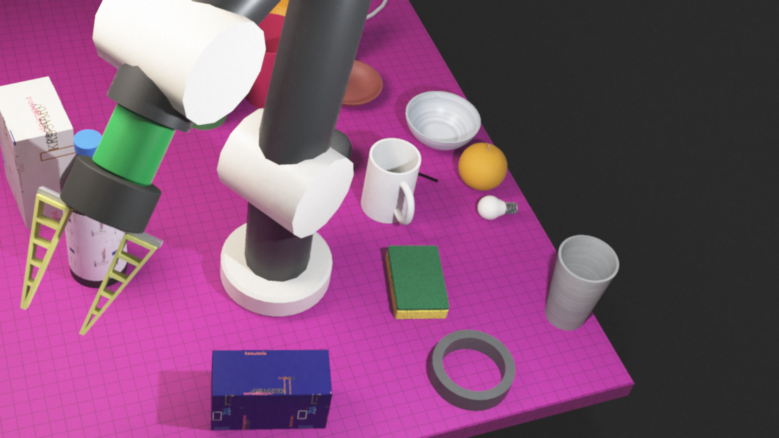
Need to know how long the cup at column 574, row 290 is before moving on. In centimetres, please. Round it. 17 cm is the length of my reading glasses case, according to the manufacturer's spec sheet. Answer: 12
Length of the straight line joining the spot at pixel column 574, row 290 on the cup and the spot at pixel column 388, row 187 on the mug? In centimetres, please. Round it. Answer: 27
